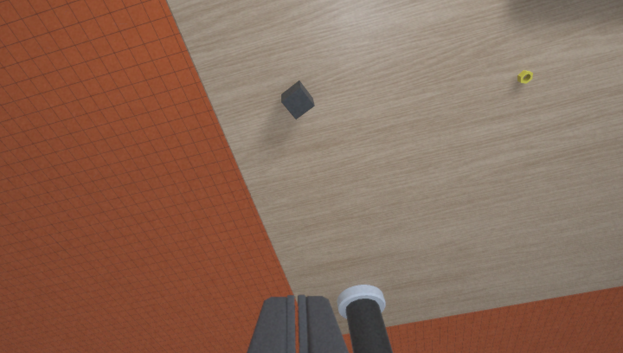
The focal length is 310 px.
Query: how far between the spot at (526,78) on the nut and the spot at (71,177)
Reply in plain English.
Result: About 1586 millimetres.
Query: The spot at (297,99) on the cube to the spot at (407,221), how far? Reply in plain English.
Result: Straight line: 278 millimetres.
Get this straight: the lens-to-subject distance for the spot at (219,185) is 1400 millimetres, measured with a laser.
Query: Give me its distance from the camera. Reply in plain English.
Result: It's 1400 millimetres, as stated.
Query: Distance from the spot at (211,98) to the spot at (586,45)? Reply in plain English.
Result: 440 millimetres
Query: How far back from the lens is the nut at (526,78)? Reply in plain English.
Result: 384 millimetres from the camera.
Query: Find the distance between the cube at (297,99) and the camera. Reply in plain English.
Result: Depth: 347 millimetres.
